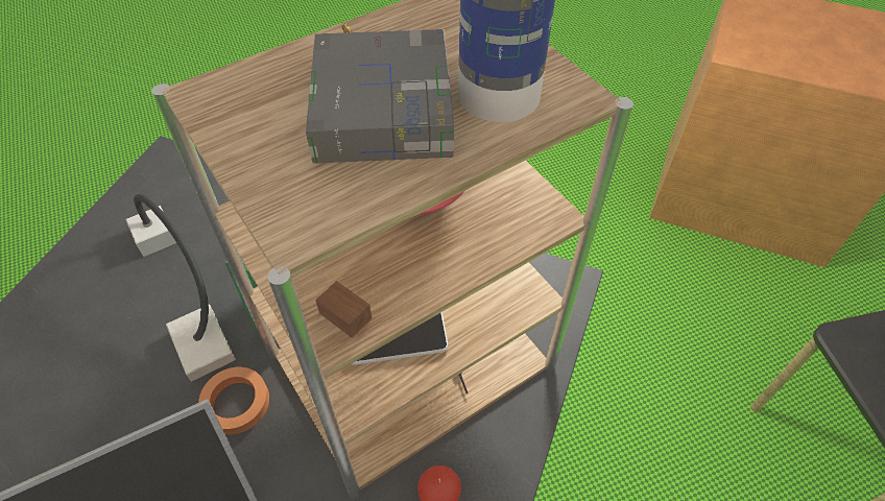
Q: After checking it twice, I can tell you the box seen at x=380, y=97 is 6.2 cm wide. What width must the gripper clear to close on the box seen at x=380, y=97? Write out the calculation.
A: Actual span: about 6.2 cm, as given
No estimate is needed, so the answer is 6.2 cm.
